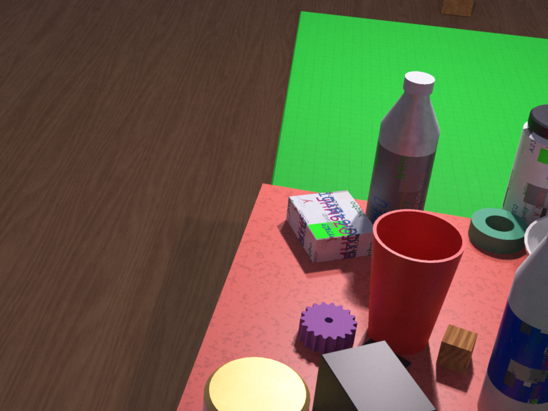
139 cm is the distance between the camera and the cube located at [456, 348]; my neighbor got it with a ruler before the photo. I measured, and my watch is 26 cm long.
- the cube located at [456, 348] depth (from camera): 139 cm
